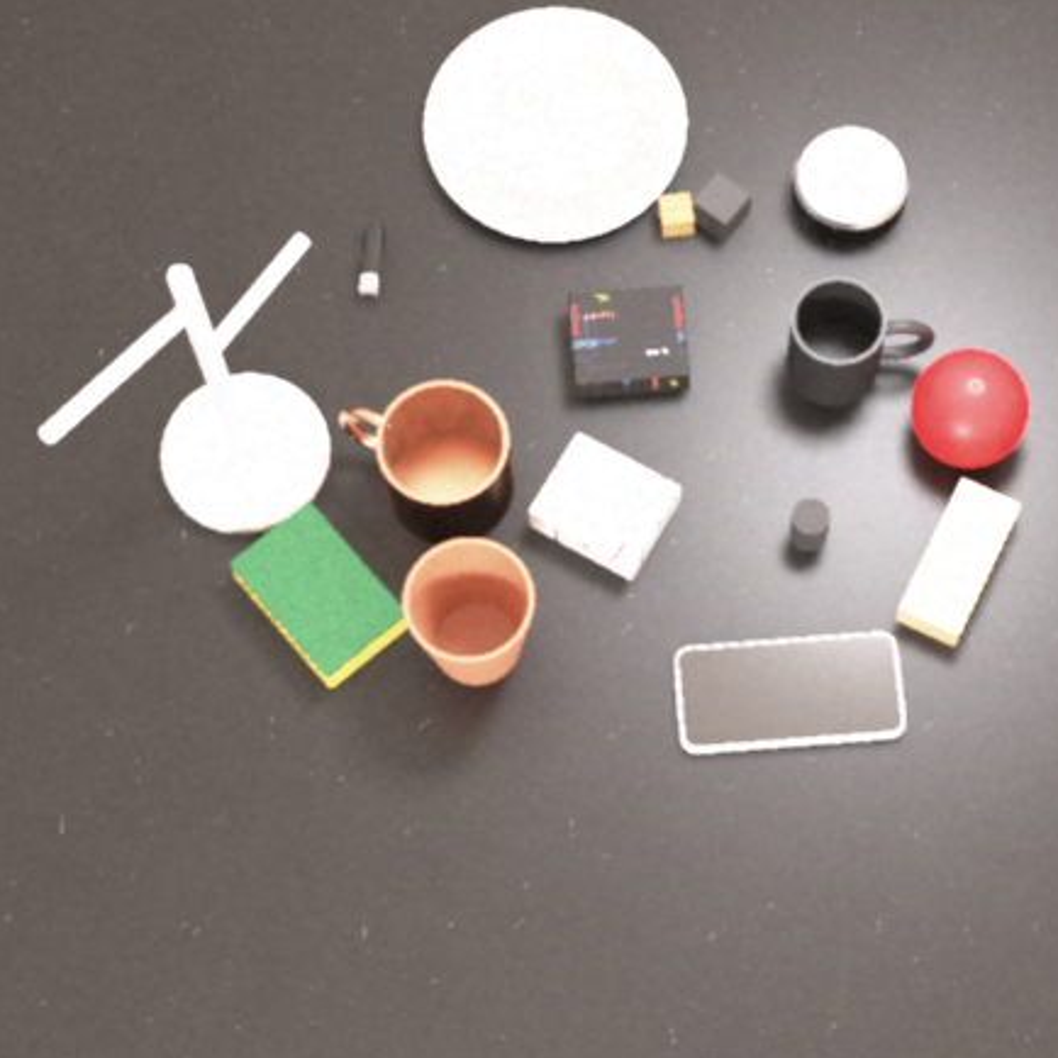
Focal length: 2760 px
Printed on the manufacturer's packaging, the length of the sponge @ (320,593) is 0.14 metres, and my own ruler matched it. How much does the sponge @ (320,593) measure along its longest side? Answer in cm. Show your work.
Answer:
True span = 14.0 cm (your figure)
So the length is 14.0 cm.
